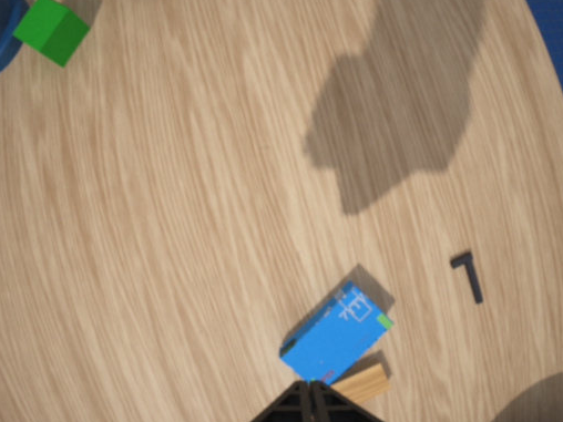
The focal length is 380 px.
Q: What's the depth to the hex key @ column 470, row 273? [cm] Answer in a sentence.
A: The hex key @ column 470, row 273 is at a depth of 25.1 centimetres.
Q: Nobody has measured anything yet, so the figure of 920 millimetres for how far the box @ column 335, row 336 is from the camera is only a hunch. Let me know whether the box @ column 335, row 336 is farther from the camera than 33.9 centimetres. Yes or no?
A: No.
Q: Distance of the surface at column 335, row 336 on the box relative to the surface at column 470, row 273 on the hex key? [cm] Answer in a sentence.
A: Going straight from the surface at column 470, row 273 on the hex key to the surface at column 335, row 336 on the box covers 11 centimetres.
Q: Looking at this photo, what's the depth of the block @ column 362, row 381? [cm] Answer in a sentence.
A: The range from the camera to the block @ column 362, row 381 is 24.5 centimetres.
